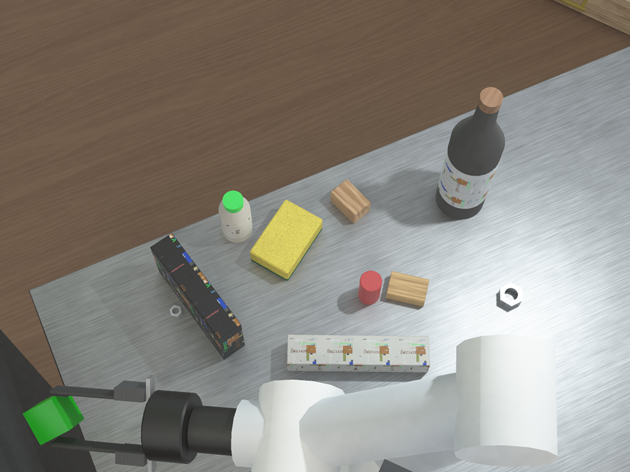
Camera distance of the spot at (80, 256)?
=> 232.4 centimeters
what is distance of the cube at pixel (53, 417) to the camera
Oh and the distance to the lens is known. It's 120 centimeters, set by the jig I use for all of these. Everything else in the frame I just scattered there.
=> 120 centimeters
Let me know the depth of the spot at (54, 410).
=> 119.8 centimeters
